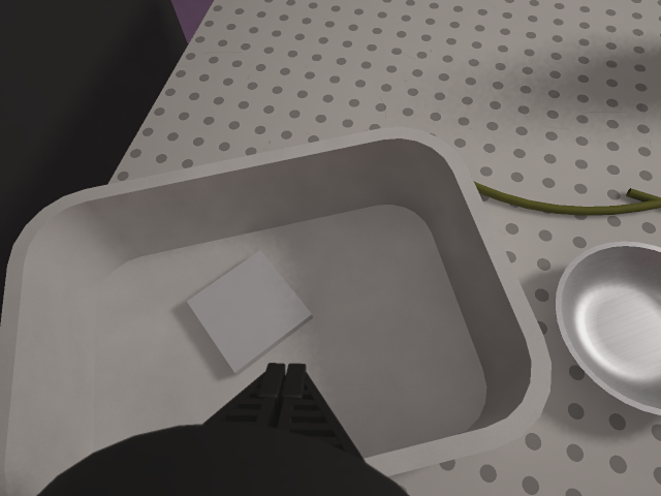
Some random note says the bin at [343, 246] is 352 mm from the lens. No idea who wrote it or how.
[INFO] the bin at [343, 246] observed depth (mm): 279
